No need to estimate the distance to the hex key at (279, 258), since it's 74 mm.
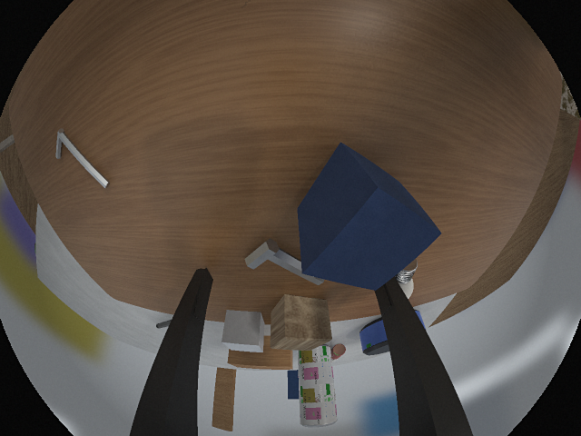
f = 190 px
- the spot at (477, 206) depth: 66 mm
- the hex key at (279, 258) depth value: 74 mm
